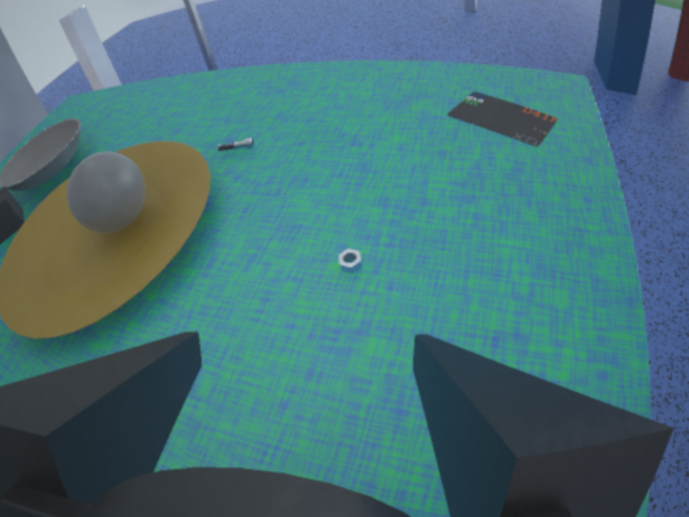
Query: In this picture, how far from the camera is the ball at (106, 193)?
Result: 27 cm
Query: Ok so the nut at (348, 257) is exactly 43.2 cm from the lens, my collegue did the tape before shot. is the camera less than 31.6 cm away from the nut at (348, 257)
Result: No
